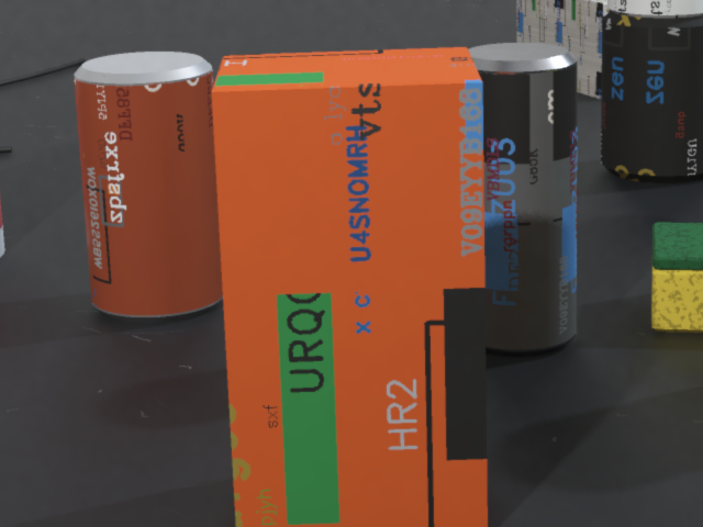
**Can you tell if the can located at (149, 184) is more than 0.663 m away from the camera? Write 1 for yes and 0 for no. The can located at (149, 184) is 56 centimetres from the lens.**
0

